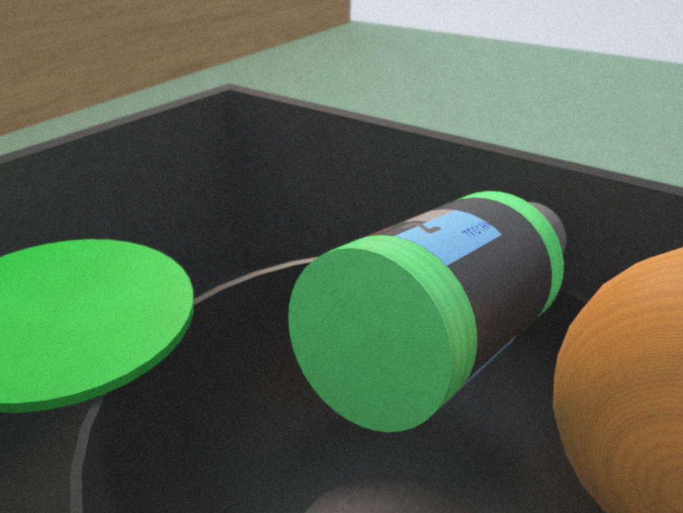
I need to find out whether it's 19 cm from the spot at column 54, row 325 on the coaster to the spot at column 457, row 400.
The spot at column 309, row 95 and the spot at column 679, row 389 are 337 cm apart.
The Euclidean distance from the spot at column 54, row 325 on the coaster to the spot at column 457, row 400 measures 16.8 cm.
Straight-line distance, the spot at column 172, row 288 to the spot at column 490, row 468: 15 cm.
